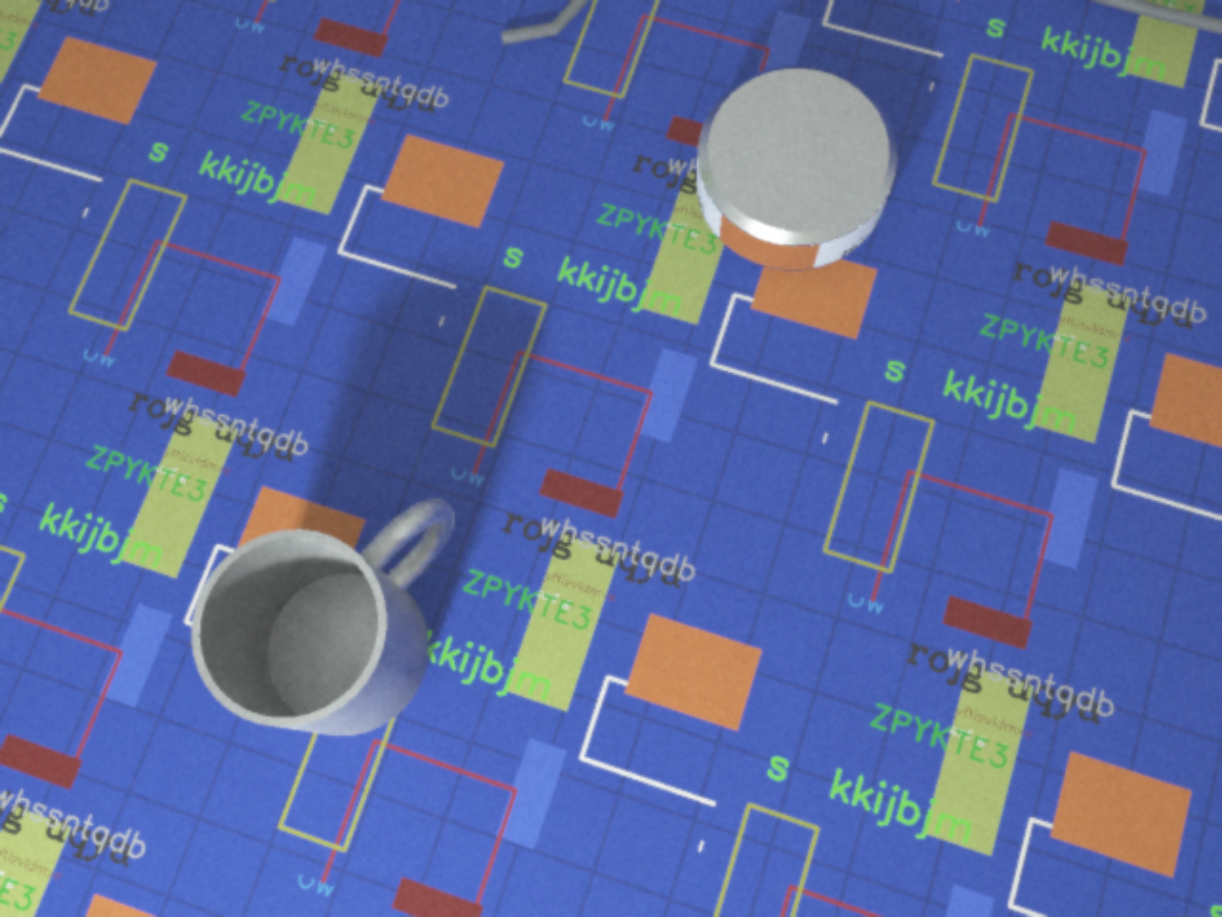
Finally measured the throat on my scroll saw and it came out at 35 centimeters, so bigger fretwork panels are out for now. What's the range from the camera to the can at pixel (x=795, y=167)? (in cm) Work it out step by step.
Real span ≈ 8.3 cm
Edges: (697, 168), (894, 168)
Apparent span = 894 − 697 = 197 px
Focal length ≈ 1260 px
Depth = focal length × real span / apparent span = 1260 × 8.3 / 197 = 53.1 cm
